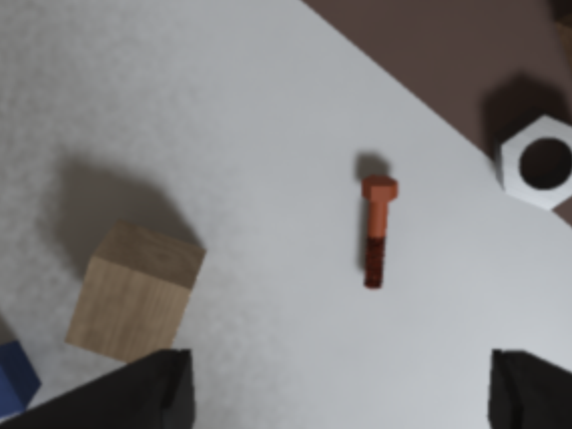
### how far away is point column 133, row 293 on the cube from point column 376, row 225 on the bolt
3.7 inches

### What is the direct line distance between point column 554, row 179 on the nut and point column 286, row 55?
4.4 inches

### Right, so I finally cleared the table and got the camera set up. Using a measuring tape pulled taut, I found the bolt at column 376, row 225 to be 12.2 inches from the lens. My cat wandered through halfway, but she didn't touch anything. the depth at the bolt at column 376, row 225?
12.2 inches

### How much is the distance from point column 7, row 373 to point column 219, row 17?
6.5 inches

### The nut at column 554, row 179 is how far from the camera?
11.8 inches

